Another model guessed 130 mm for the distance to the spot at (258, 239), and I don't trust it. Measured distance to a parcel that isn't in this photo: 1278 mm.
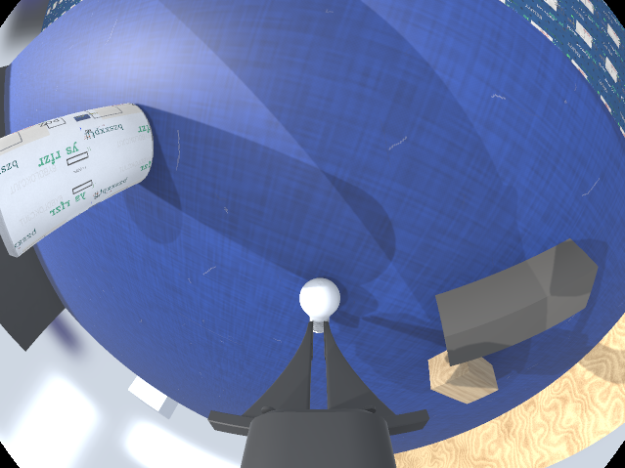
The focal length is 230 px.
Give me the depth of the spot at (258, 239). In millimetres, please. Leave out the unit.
152
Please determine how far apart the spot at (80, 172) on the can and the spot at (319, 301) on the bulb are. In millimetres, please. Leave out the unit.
159
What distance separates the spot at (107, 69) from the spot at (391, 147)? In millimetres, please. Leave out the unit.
235
